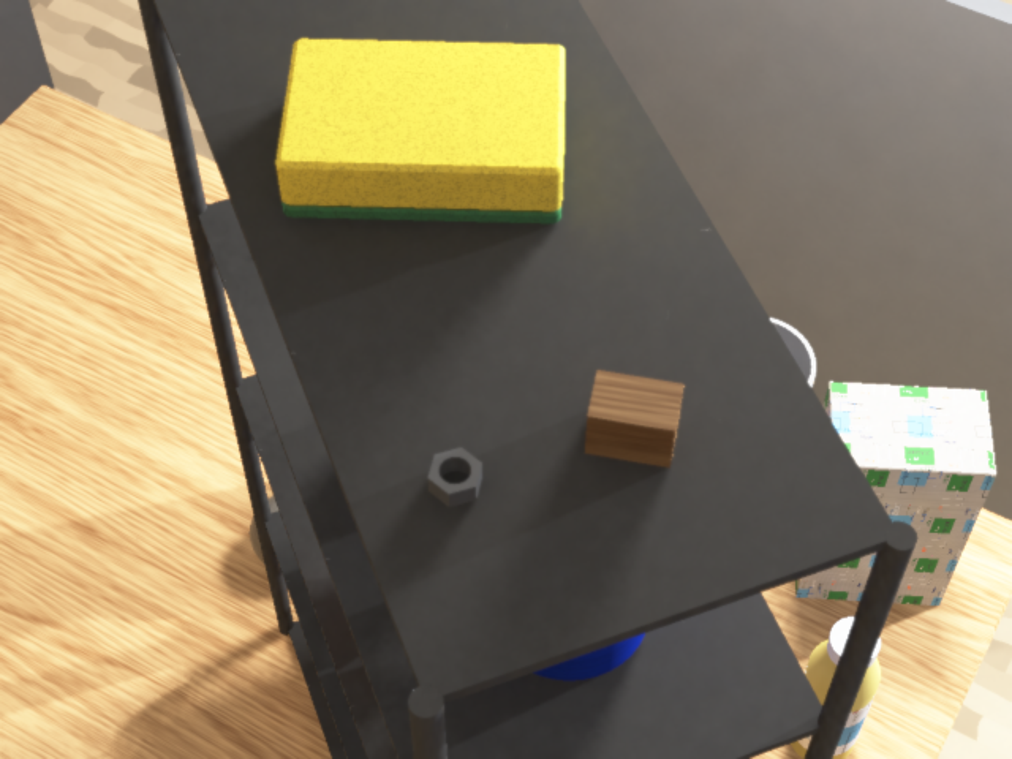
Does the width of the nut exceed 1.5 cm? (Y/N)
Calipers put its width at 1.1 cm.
N

